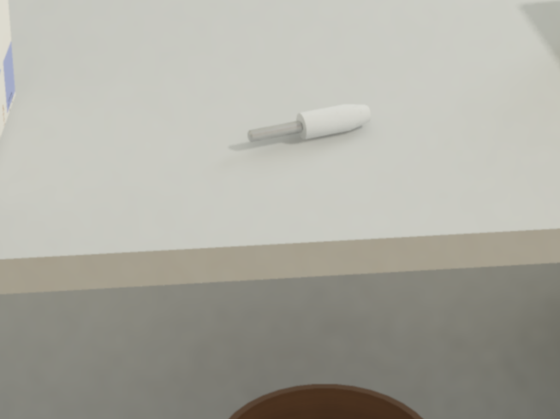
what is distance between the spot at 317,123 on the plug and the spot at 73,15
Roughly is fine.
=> 13 cm
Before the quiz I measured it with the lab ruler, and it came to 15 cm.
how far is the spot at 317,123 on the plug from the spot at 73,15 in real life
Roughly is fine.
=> 15 cm
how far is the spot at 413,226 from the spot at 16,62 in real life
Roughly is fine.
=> 20 cm
